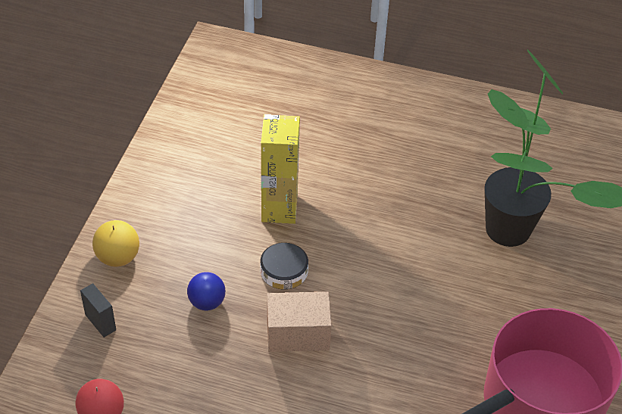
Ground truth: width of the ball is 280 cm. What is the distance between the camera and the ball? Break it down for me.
280 cm can't be right, so I'll go by the picture.
True size ~ 6.5 cm
Opposite edges: (187, 291), (225, 291)
Apparent size = 225 - 187 = 38 px
Focal length ~ 1180 px
Distance from the camera = focal length * true size / apparent size = 1180 * 6.5 / 38 = 201.8 cm
